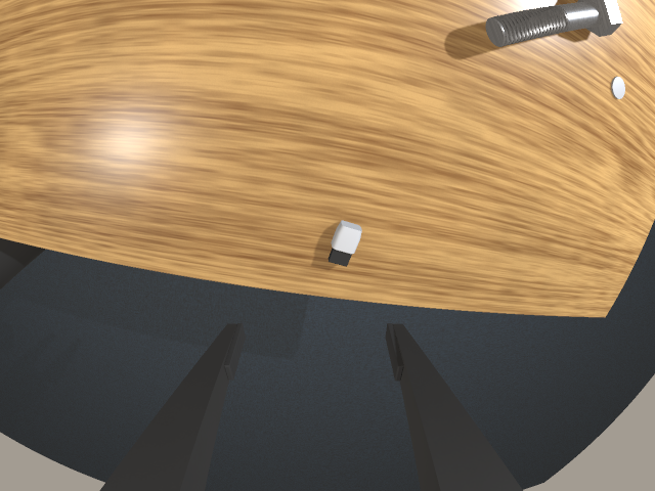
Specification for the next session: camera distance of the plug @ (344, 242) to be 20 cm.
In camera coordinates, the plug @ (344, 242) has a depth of 21 cm.
